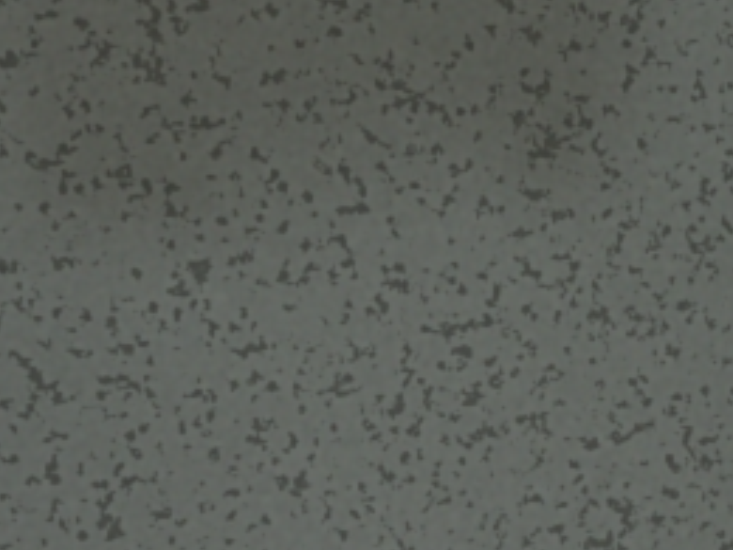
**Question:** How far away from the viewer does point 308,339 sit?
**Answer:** Estimated at 20.7 cm.

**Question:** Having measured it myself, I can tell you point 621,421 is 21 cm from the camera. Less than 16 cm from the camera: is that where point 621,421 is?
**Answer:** No

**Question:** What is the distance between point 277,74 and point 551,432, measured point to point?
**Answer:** It comes to 9.1 cm.

